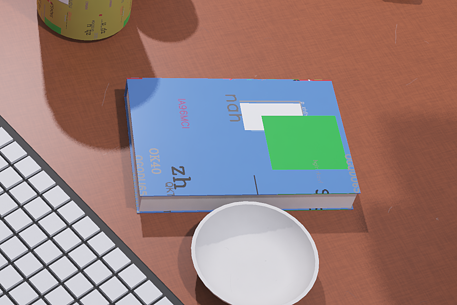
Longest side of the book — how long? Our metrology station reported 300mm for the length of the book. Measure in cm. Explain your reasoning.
Physical span = 30.0 cm (from the question)
So the length is 30.0 cm.
